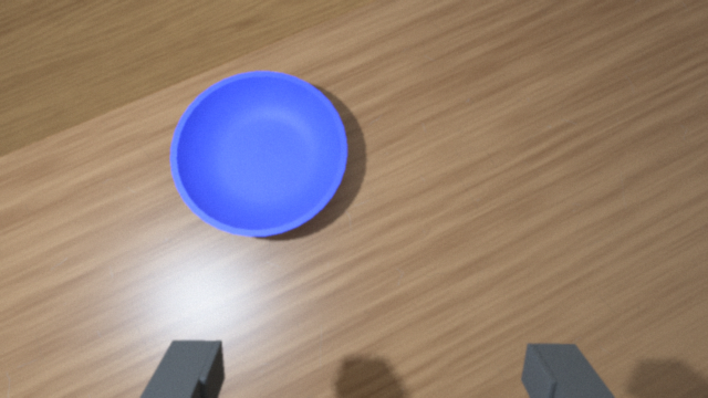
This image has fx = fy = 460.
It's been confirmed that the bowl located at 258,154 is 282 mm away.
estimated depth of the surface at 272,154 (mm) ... 282
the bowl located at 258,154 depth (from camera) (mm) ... 282
